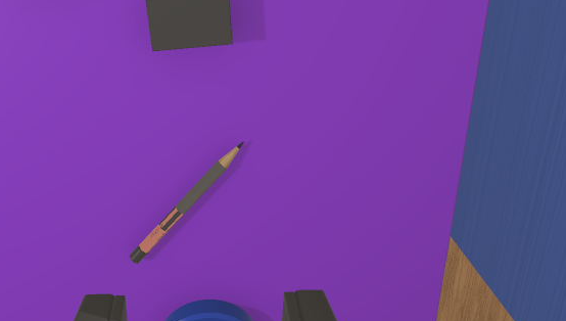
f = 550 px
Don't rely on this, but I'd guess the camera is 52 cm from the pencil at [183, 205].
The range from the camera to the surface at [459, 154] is 46 cm.
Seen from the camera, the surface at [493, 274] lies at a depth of 103 cm.
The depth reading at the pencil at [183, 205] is 43 cm.
